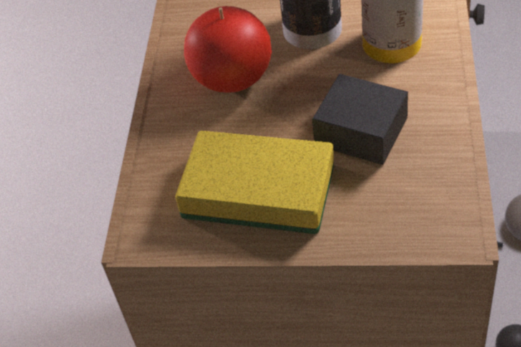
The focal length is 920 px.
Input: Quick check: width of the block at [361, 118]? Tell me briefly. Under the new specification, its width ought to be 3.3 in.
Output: 2.5 in or so.
